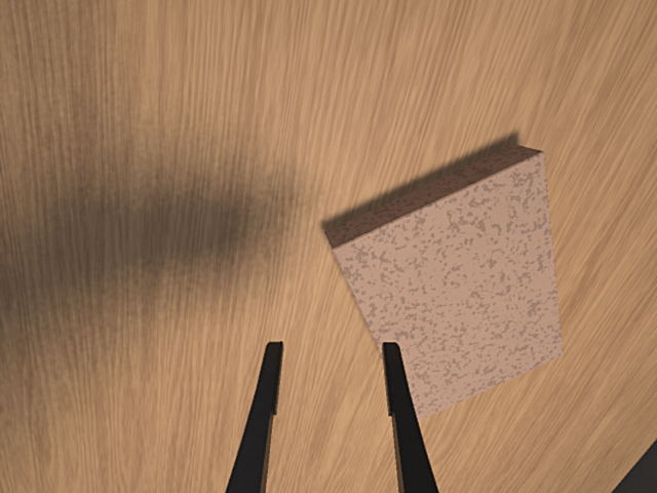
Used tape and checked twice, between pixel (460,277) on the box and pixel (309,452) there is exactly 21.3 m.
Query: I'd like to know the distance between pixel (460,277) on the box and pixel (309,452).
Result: I think there's been a mix-up: it looks like 21.3 cm, not 21.3 m.
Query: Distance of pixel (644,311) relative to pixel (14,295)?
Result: Approximately 48.4 cm.
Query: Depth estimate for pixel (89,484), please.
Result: Roughly 27.4 cm.
